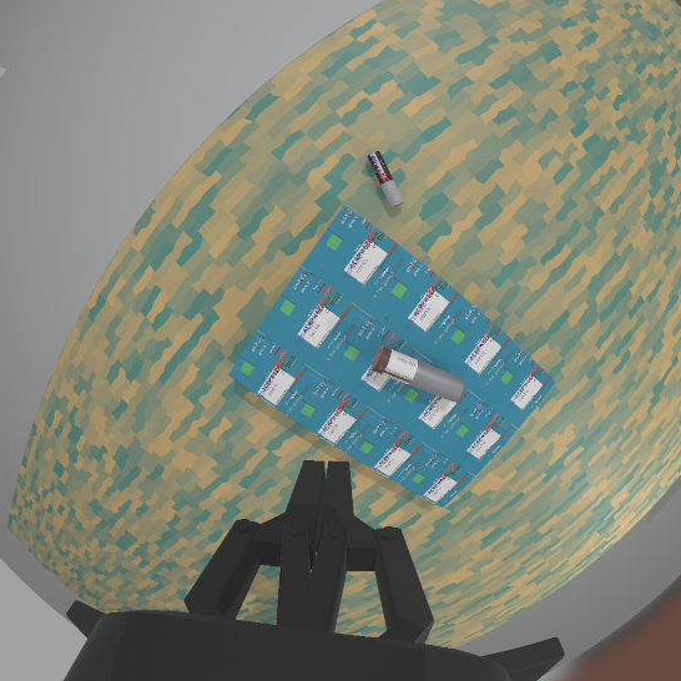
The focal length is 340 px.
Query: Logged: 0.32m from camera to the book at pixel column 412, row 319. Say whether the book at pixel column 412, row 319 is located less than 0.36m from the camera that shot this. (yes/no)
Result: yes
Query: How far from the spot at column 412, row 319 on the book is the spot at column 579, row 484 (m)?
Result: 0.41
